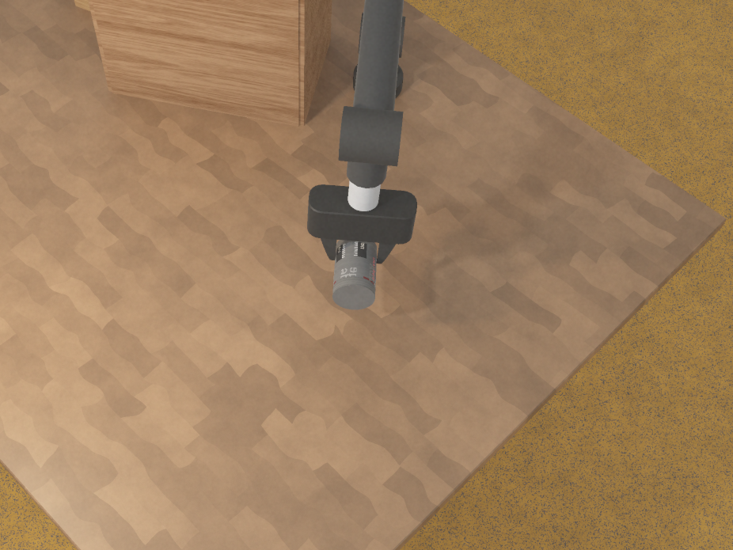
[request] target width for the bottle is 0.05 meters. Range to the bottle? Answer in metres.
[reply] 1.45
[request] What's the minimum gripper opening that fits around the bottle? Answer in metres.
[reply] 0.06
